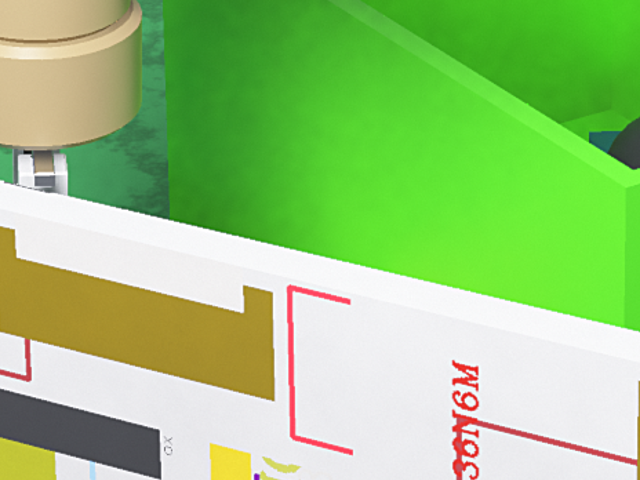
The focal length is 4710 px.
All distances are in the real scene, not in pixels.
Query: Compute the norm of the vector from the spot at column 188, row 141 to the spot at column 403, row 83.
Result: 0.22 metres
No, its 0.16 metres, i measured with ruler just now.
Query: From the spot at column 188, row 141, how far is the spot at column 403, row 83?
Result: 0.16 metres
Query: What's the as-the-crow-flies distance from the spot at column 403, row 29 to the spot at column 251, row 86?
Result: 0.1 metres
